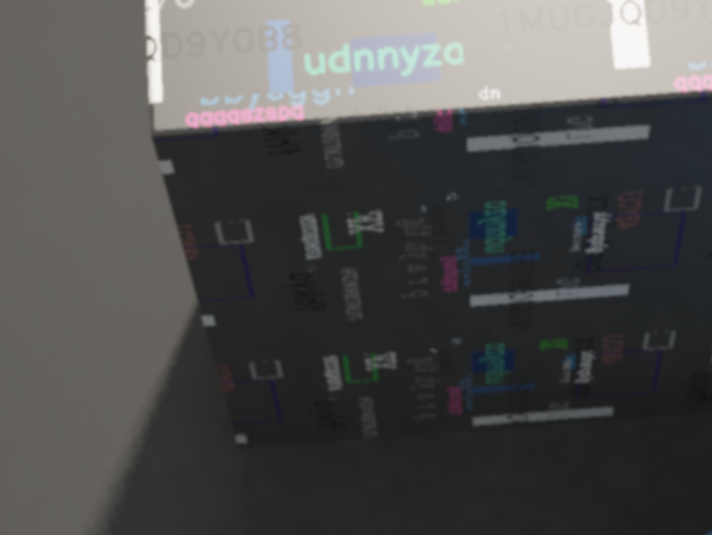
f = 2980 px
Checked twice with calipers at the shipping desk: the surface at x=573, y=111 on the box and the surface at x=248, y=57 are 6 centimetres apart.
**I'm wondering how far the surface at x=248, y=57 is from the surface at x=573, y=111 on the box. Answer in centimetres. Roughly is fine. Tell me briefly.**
6 centimetres

